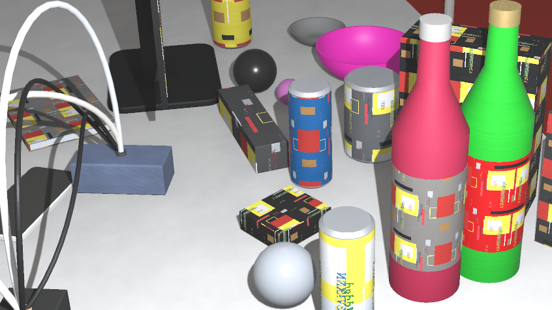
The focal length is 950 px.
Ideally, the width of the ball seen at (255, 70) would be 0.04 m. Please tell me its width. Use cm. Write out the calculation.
Depth ≈ 140.6 cm
Opposite edges: (235, 60), (274, 79)
Span in the image = √((274 − 235)² + (79 − 60)²) = 43 px
Physical span = depth × span in the image / focal length = 140.6 × 43 / 950 = 6.4 cm
